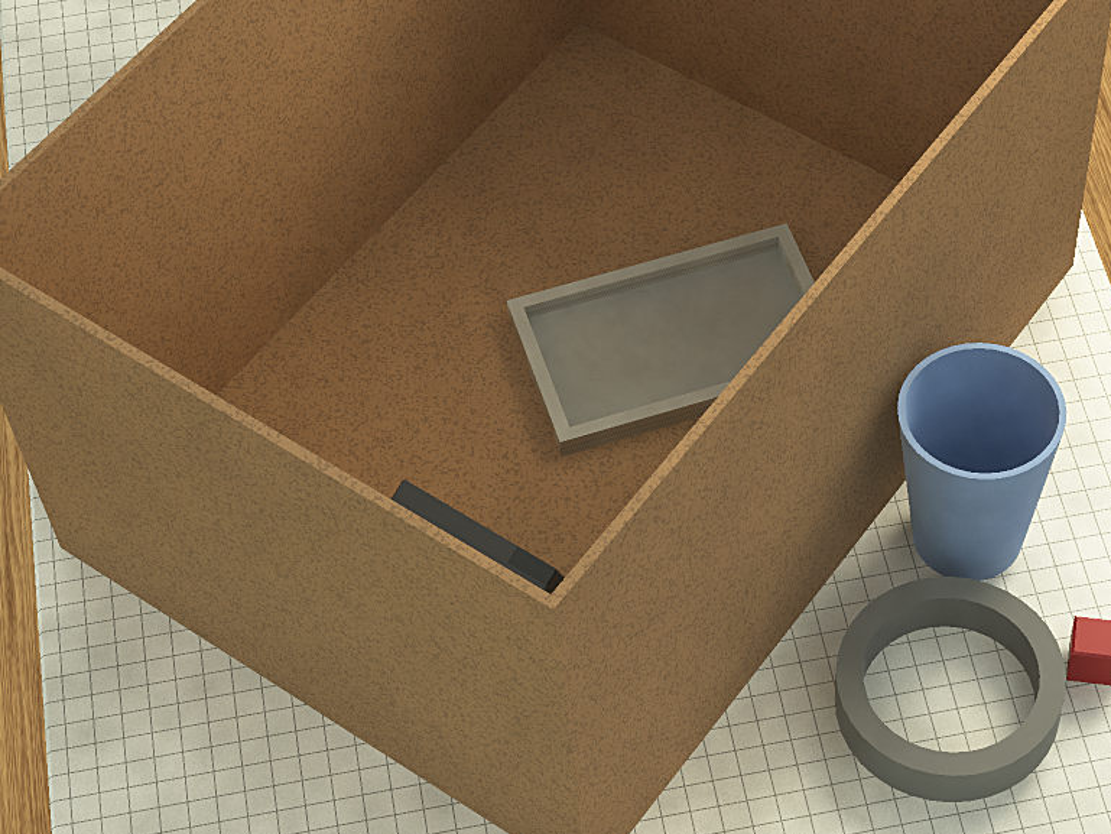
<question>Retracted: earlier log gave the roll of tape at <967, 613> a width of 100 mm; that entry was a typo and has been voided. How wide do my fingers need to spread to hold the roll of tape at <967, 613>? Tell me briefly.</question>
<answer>It's about 97 mm across.</answer>
